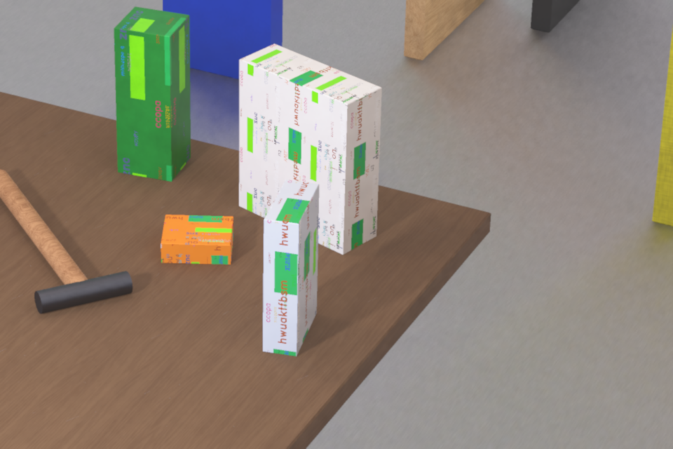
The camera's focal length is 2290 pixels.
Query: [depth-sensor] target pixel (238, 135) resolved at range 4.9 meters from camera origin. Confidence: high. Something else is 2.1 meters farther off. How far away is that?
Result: It works out to 7 meters.
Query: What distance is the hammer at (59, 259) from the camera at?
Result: The camera is 2.65 meters from the hammer at (59, 259).
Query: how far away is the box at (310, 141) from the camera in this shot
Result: 2.68 meters from the camera.
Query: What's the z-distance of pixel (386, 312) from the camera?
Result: 2.61 meters.
